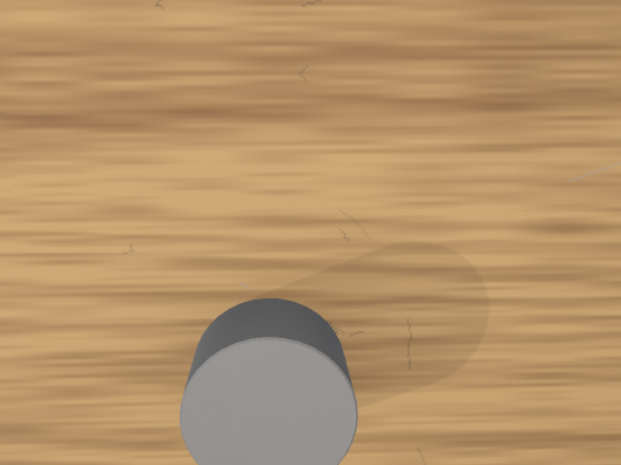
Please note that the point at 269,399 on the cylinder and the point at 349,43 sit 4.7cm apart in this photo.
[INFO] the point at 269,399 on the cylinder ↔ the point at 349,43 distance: 4.7cm.
